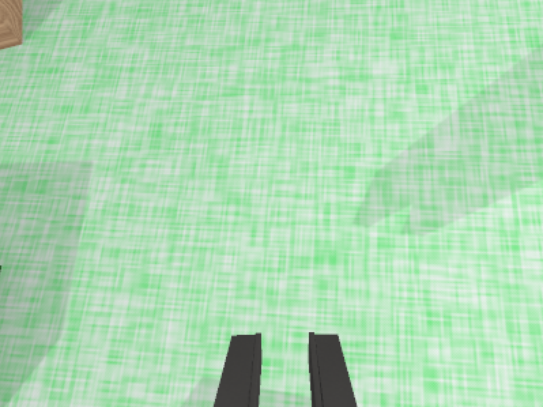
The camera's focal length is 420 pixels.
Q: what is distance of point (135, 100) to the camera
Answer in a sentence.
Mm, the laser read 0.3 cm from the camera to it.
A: About 18.2 cm, going by the photo. Is 0.3 cm a typo?
